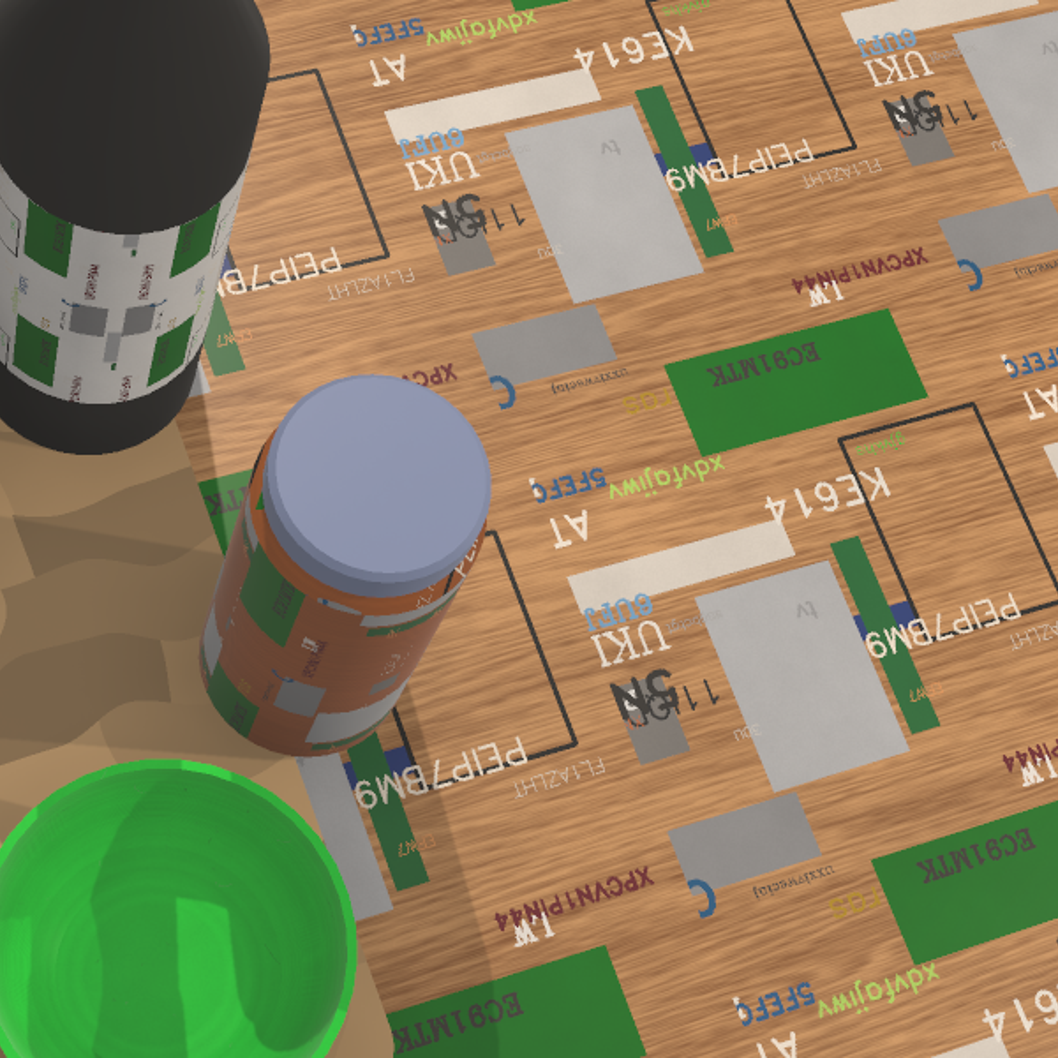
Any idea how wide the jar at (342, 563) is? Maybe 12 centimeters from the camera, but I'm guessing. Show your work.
Depth ≈ 71.7 cm
Opposite edges: (238, 514), (443, 617)
Size in pixels = √((443 − 238)² + (617 − 514)²) = 229 px
Focal length ≈ 2560 px
True size = depth × size in pixels ÷ focal length = 71.7 × 229 ÷ 2560 = 6.4 cm
